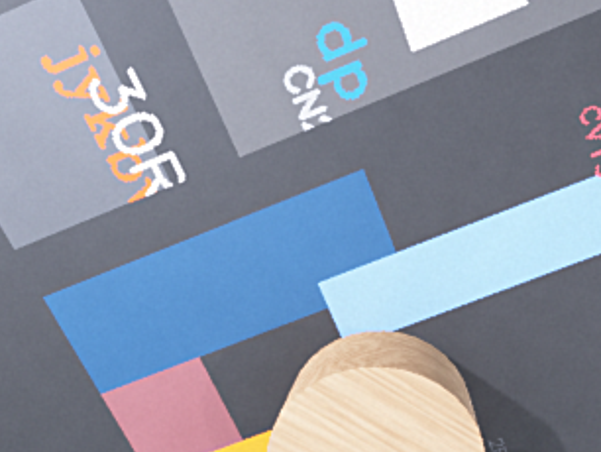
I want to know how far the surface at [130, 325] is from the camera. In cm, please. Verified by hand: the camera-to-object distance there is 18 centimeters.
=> 18cm
